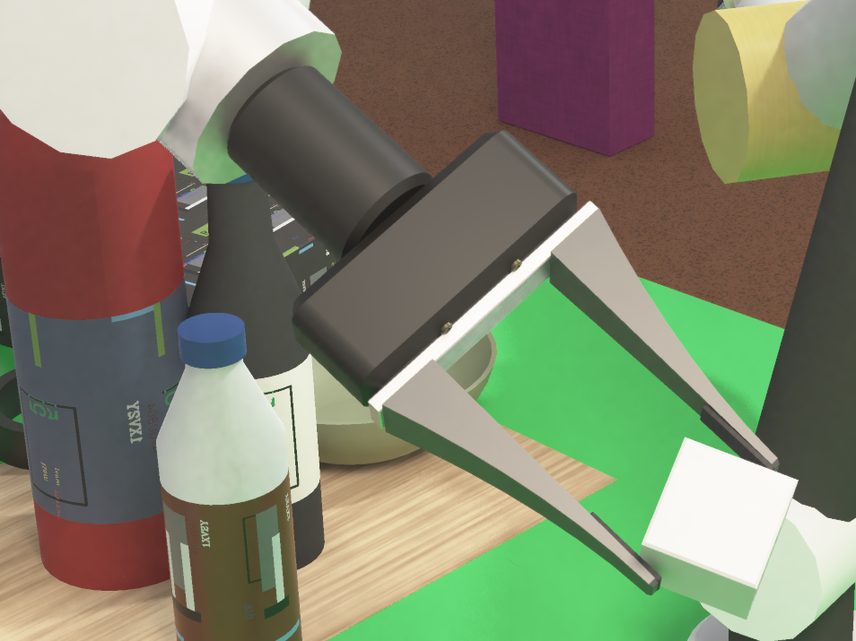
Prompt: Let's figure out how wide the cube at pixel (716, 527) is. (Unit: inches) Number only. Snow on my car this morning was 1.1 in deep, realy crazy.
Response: 1.6

